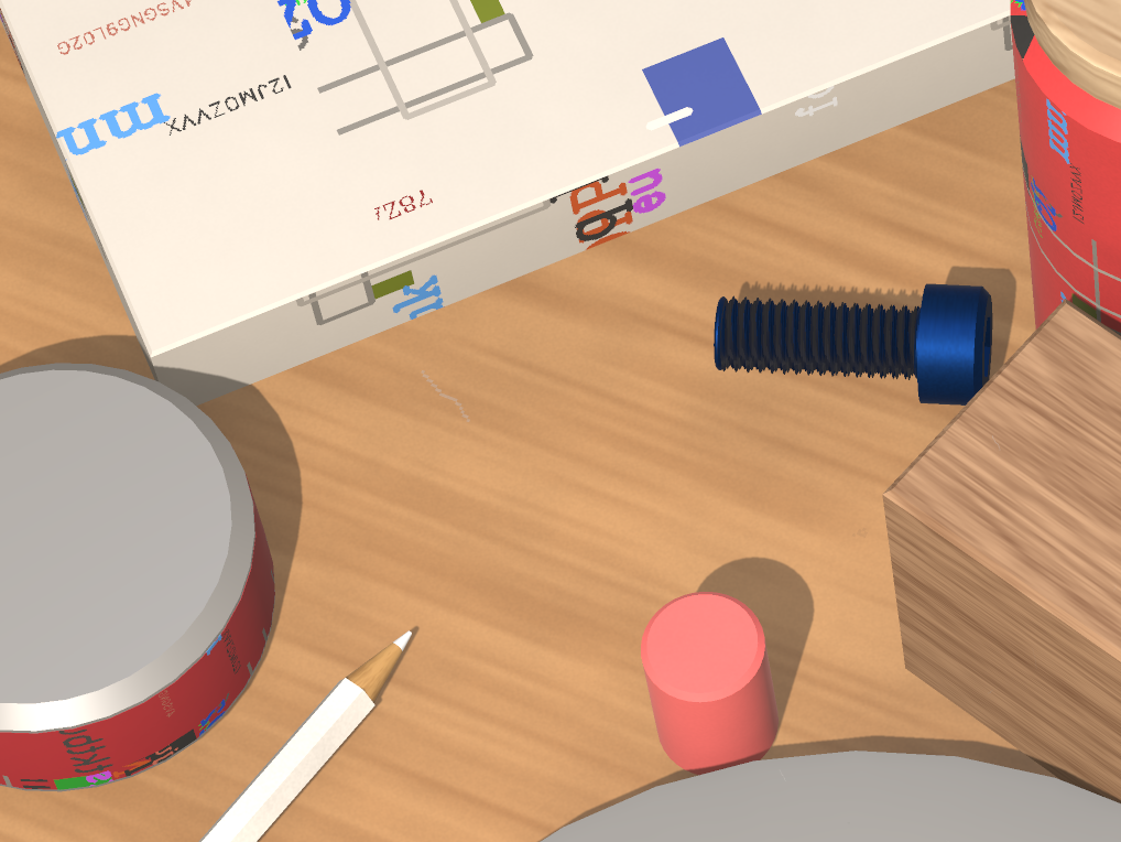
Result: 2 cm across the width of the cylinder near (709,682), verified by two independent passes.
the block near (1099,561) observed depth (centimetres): 92.3
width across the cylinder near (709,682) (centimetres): 2
